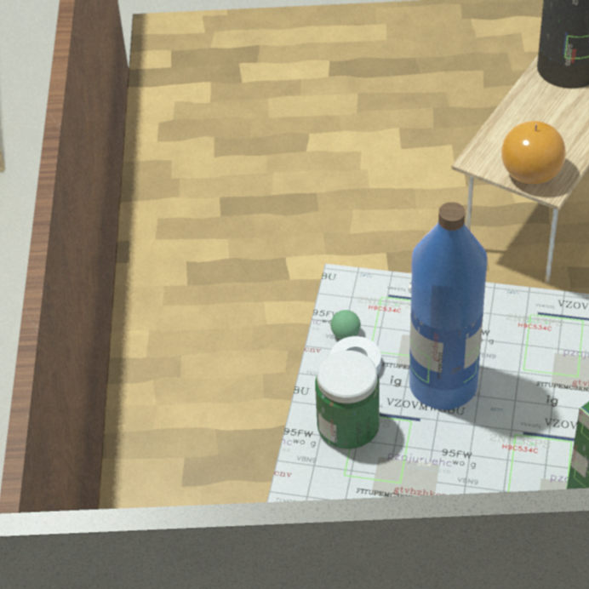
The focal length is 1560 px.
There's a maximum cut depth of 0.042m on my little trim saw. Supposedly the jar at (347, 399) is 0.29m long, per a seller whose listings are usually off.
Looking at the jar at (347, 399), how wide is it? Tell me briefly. I'd put it at 0.08m.
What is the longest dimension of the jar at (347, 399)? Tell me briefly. Probably 0.12m.
